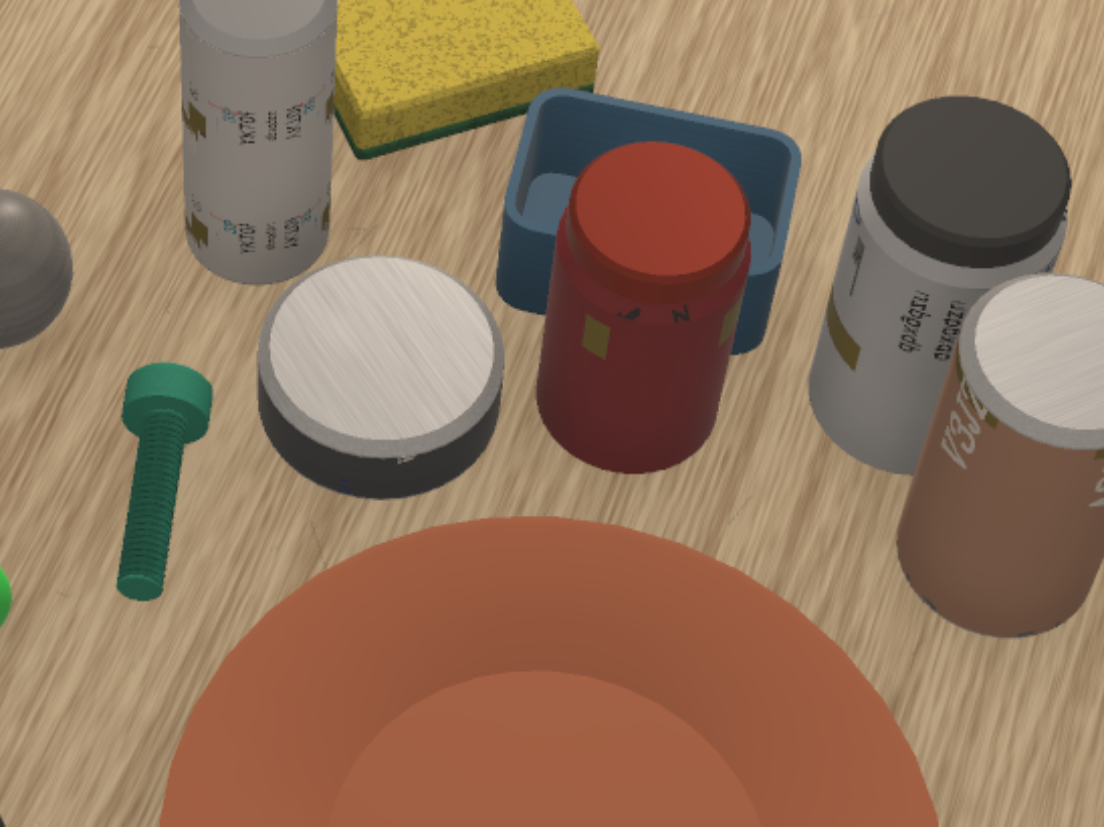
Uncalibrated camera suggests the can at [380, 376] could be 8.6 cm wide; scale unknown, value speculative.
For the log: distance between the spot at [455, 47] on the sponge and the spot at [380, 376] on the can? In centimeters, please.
15.9
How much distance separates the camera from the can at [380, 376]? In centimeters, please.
101
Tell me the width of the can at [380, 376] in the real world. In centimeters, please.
8.2
